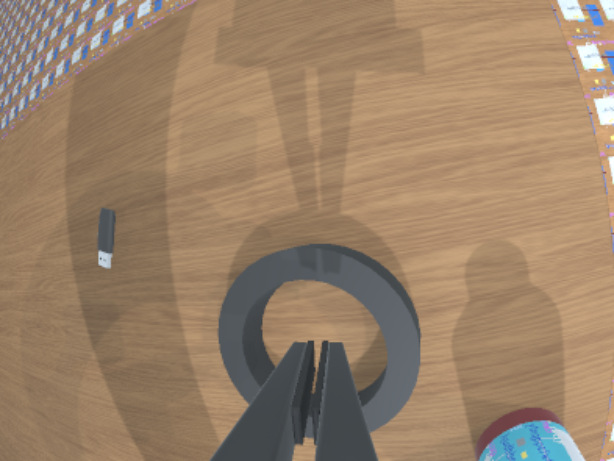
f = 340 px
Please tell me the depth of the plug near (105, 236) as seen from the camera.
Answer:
Depth: 0.23m.
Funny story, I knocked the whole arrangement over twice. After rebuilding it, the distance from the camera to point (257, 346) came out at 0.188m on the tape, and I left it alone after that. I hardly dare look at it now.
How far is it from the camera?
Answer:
0.188m, going by the figure you gave.
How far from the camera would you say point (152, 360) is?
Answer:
The depth is 0.23m.
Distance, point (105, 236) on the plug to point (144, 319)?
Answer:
Straight line: 0.068m.
